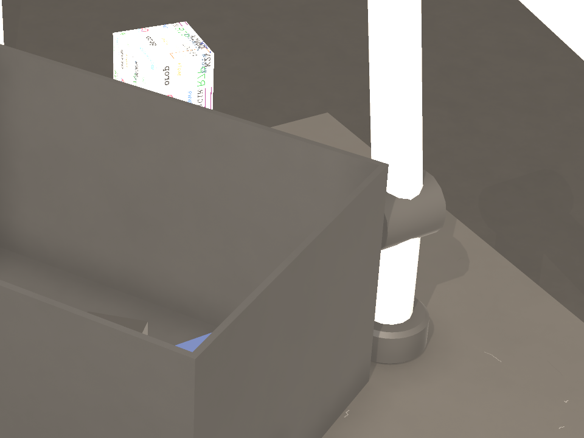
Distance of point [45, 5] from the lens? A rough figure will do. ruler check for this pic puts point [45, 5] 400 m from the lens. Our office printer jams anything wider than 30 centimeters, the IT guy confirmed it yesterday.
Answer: About 396 centimeters, going by the photo. Is 400 m a typo?
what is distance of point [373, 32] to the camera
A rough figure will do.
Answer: approximately 137 centimeters
